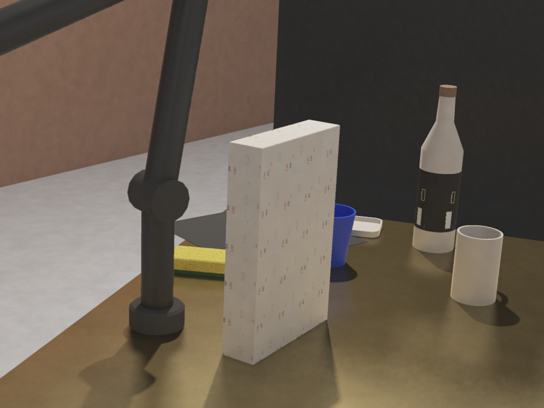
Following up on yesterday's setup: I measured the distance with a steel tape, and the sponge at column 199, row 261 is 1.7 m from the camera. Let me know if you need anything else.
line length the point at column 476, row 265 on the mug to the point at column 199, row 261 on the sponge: 0.48 m
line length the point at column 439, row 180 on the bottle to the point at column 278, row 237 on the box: 0.58 m
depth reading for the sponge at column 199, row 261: 1.7 m
